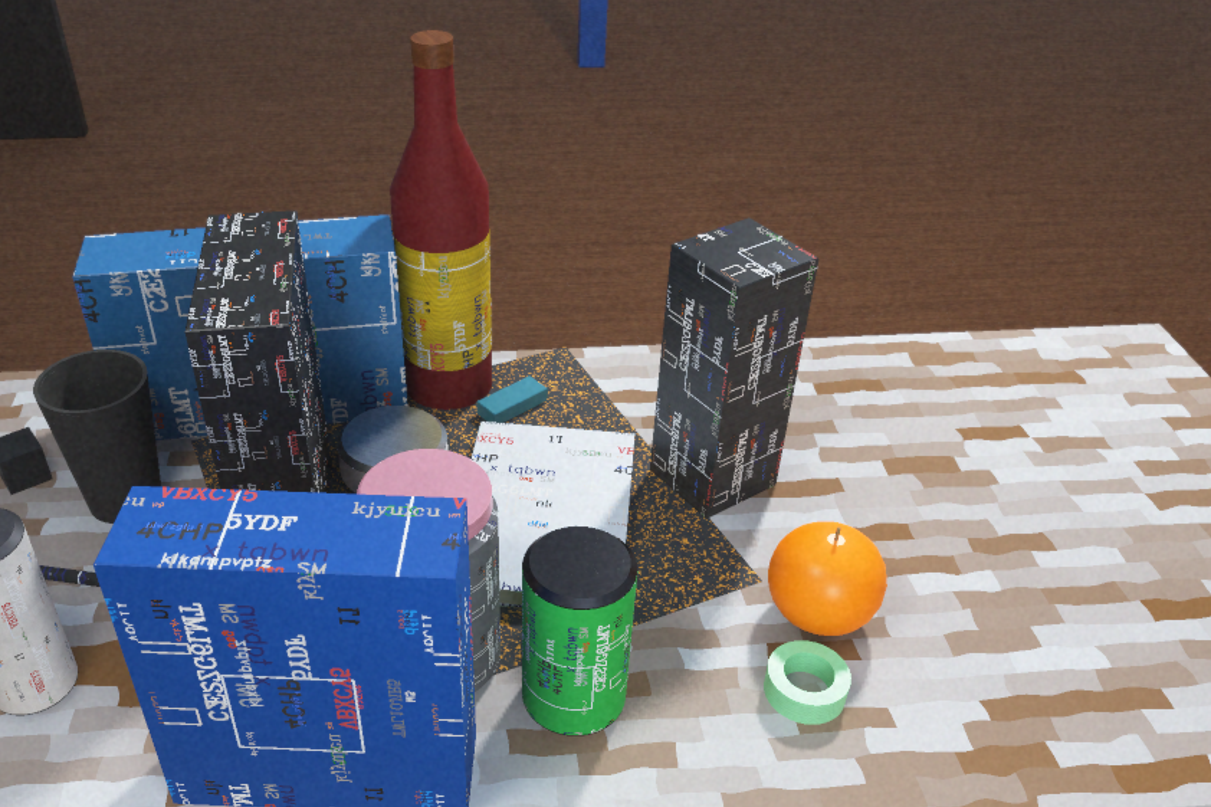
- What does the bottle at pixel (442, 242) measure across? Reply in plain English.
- Somewhere near 7.2 centimetres.
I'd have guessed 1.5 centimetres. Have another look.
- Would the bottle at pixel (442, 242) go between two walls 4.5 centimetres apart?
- No
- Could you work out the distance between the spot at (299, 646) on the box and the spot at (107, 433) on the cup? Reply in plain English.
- Approximately 30 centimetres.
